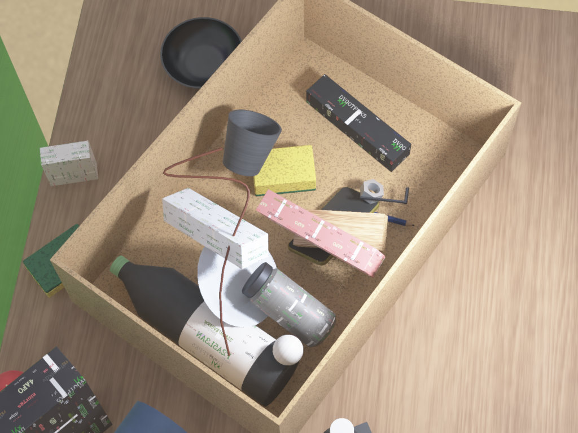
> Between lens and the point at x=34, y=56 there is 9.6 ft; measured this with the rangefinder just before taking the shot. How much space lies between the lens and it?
9.6 ft.
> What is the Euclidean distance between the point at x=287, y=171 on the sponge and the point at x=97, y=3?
1.6 ft.
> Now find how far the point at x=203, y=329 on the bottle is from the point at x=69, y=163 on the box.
1.2 ft.
